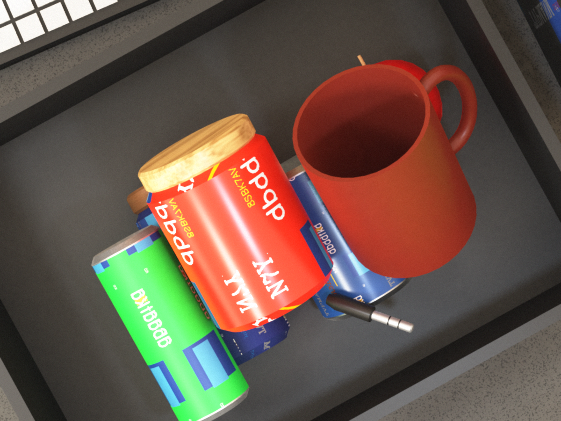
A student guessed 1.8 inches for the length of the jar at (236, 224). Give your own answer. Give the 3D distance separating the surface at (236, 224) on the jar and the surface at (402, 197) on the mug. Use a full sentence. The Euclidean distance from the surface at (236, 224) on the jar to the surface at (402, 197) on the mug measures 4.4 inches.
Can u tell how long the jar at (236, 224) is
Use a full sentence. The true length of the jar at (236, 224), not its pixel size, is 5.5 inches.
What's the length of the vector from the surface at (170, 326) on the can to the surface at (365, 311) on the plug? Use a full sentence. A straight line from the surface at (170, 326) on the can to the surface at (365, 311) on the plug would be 5.2 inches long.
